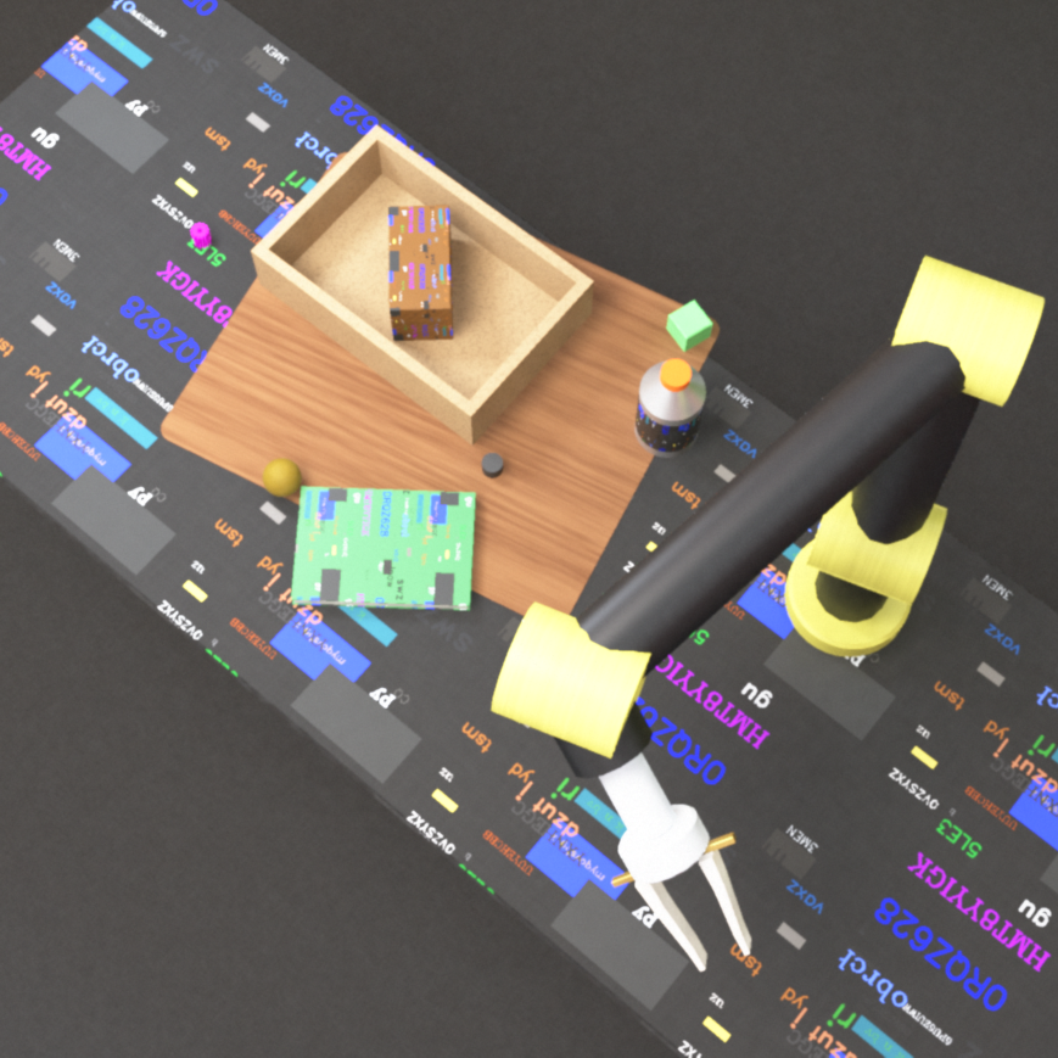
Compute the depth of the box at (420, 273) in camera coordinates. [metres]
1.98 m
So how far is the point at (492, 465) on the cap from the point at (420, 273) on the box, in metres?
0.22 m
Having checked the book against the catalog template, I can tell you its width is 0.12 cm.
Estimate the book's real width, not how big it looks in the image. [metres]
0.12 cm can't be right. It looks like about 0.12 m.
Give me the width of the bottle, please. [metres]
0.06 m
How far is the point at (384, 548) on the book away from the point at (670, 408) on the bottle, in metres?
0.32 m
